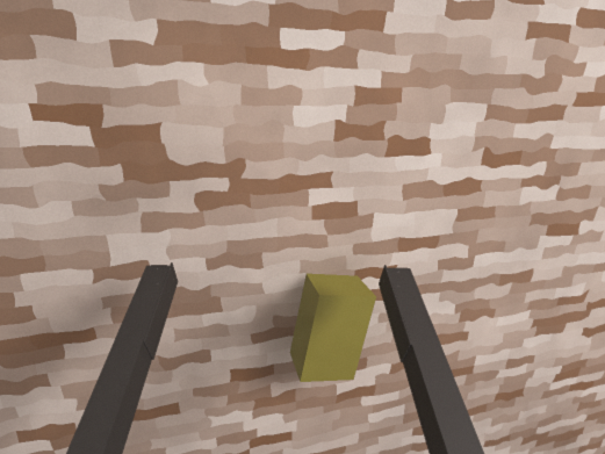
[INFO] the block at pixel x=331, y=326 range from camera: 16.8 cm
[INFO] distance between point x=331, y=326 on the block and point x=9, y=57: 17.8 cm
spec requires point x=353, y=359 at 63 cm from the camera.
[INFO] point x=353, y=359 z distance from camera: 18 cm
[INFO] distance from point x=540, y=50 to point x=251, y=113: 15.6 cm
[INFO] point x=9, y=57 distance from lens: 10.9 cm
